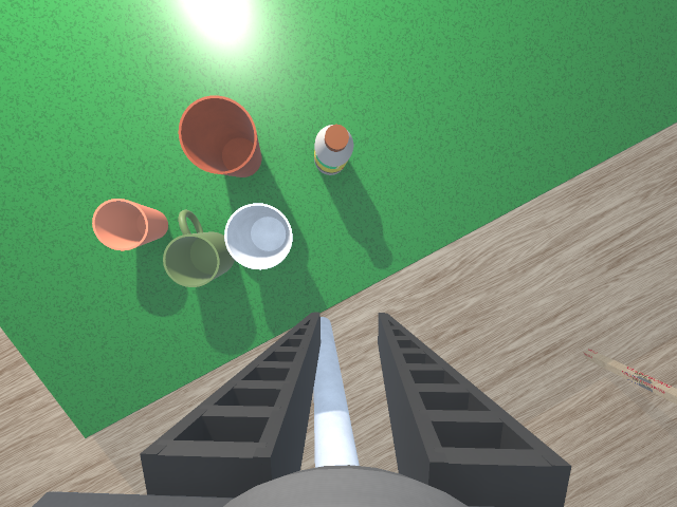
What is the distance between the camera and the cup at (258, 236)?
roughly 0.46 m
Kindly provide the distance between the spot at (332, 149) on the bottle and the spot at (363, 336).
roughly 1.148 m
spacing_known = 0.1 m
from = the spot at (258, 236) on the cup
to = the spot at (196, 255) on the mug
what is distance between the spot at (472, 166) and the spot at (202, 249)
roughly 0.458 m
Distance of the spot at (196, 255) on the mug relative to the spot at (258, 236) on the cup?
0.1 m
